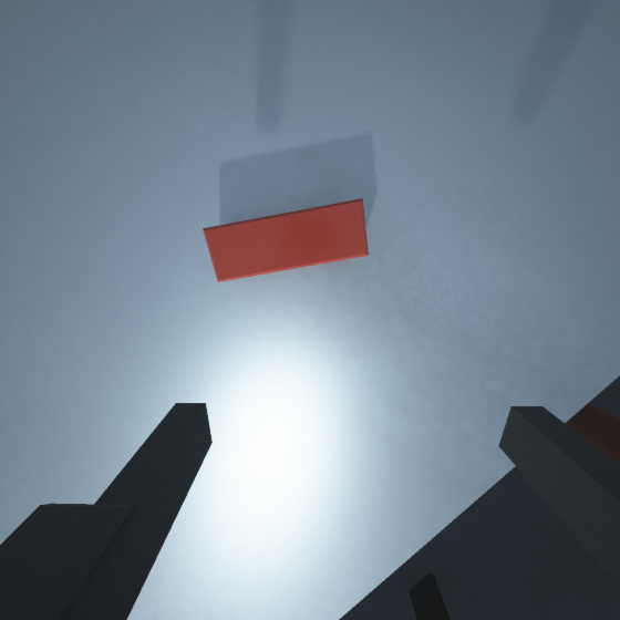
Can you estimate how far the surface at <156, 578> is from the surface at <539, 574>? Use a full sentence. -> Taking depth into account, the surface at <539, 574> and the surface at <156, 578> are 2749 millimeters apart.
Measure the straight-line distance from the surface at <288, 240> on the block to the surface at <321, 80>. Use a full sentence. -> A straight line from the surface at <288, 240> on the block to the surface at <321, 80> would be 93 millimeters long.
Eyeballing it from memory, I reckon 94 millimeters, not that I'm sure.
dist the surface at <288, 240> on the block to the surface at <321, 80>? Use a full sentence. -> Measured in 3D, the distance from the surface at <288, 240> on the block to the surface at <321, 80> is 93 millimeters.
